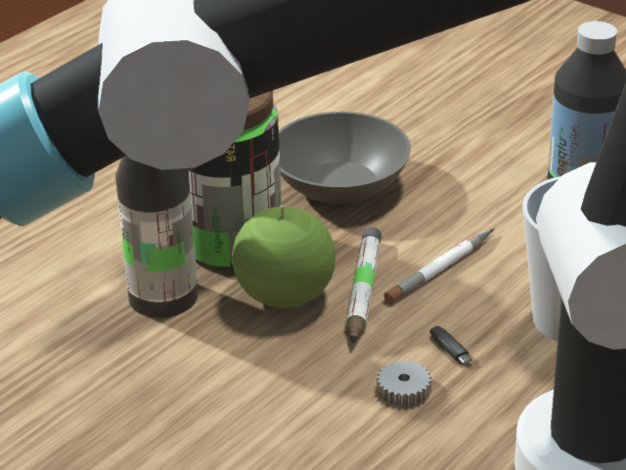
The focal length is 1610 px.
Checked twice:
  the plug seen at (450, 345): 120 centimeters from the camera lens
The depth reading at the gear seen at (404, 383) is 116 centimeters.
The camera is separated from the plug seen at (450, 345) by 120 centimeters.
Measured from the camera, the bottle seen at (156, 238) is 120 centimeters away.
